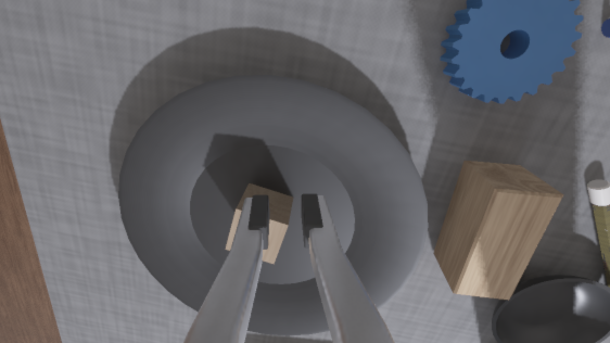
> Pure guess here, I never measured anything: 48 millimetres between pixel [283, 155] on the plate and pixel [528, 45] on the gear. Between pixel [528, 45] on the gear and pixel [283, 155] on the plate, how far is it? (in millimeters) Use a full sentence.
The Euclidean distance from pixel [283, 155] on the plate to pixel [528, 45] on the gear measures 147 millimetres.
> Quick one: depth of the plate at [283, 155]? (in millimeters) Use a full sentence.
Seen from the camera, the plate at [283, 155] lies at a depth of 198 millimetres.
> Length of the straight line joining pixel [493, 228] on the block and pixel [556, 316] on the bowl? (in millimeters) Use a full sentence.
Pixel [493, 228] on the block and pixel [556, 316] on the bowl are 150 millimetres apart.
